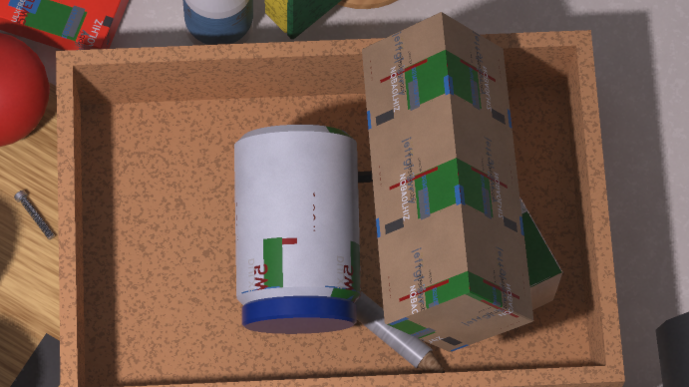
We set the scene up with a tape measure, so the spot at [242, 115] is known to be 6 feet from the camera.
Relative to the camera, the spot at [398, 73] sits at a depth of 6 feet.
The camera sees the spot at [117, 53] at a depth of 6 feet.
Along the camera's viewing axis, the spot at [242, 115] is 6 feet out.
